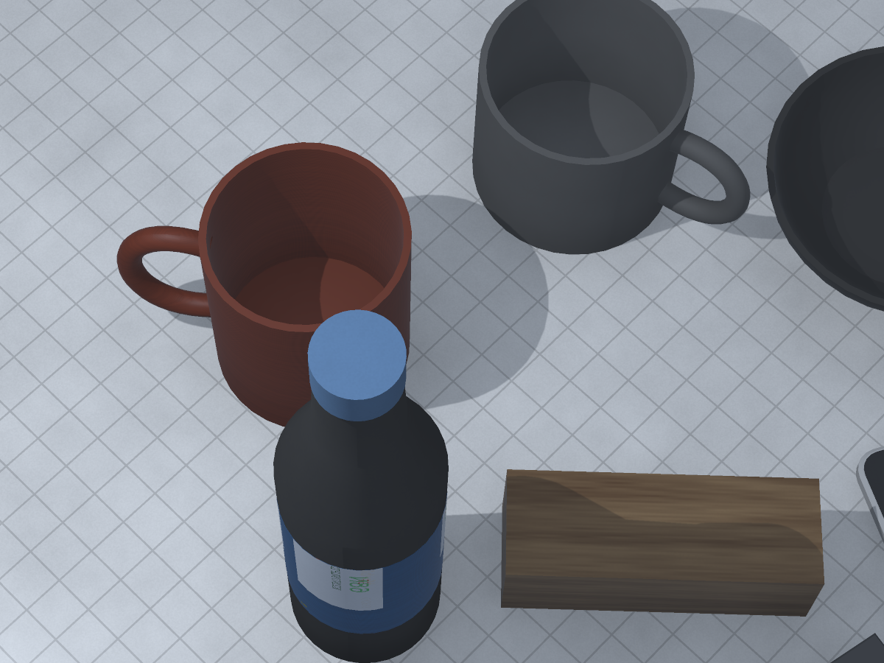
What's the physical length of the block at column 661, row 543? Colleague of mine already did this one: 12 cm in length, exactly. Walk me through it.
Actual size = 12.0 cm (your figure)
There's nothing to calculate: the length is 12.0 cm.
